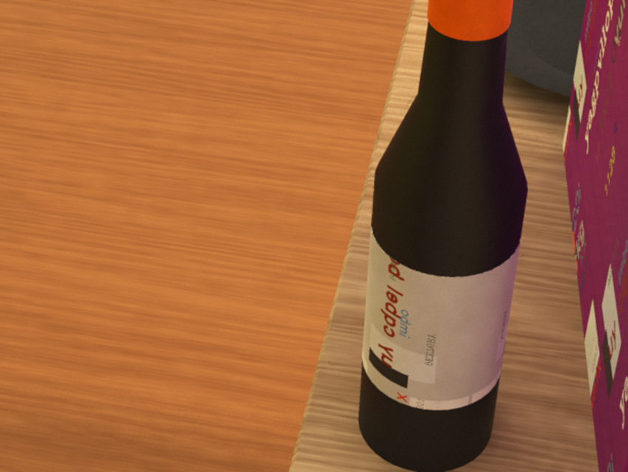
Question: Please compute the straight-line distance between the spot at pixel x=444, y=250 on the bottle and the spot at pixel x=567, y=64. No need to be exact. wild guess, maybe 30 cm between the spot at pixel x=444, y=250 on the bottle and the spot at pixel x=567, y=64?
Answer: 34 cm

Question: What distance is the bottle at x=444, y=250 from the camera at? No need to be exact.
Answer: 60 cm

